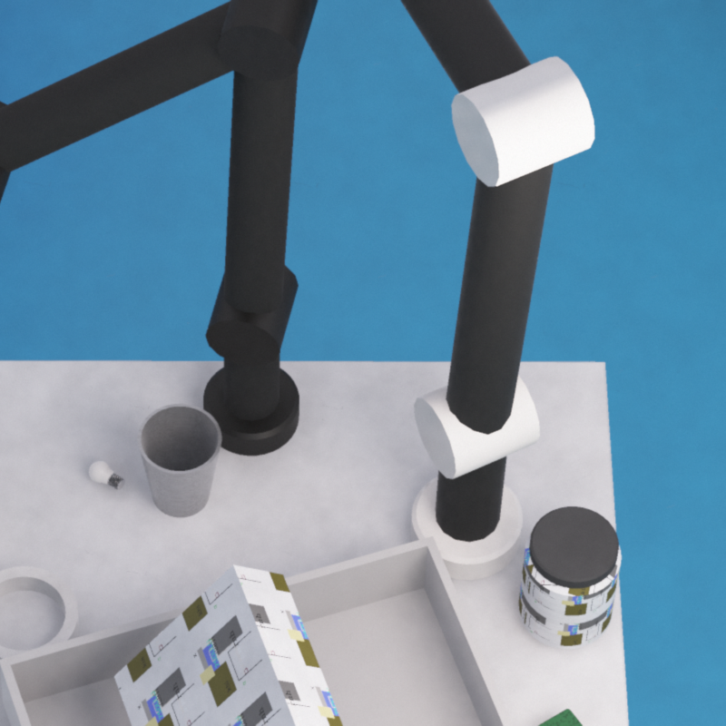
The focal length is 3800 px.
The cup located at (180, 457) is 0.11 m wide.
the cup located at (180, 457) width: 0.11 m
